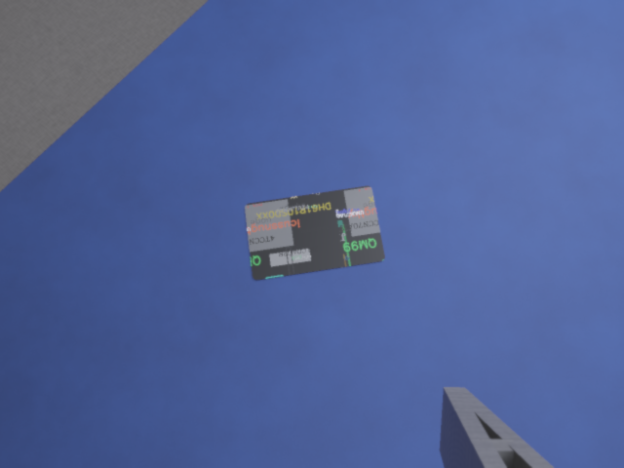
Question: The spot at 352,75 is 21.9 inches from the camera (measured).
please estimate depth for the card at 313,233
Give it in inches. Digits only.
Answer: 19.7

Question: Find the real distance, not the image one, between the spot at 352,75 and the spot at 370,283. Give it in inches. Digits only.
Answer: 8.2

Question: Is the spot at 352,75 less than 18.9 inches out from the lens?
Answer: No

